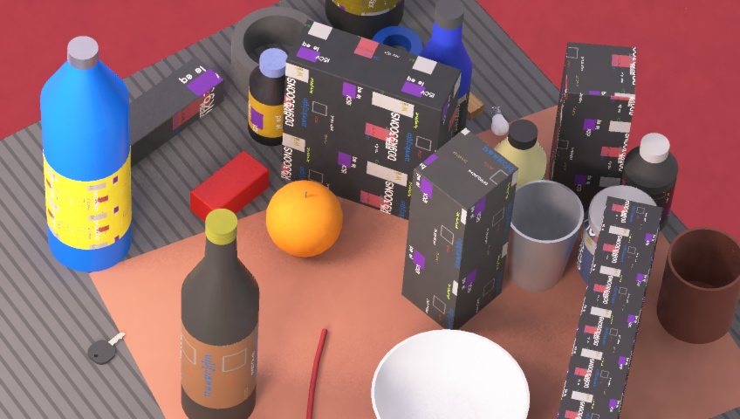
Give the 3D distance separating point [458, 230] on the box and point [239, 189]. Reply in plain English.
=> Looks like 0.3 metres.
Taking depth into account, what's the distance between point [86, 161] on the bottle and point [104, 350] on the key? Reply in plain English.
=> 0.21 metres
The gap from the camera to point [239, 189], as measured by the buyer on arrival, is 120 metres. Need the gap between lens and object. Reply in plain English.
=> It looks closer to 3.31 metres, so I'd double-check that 120 metres.
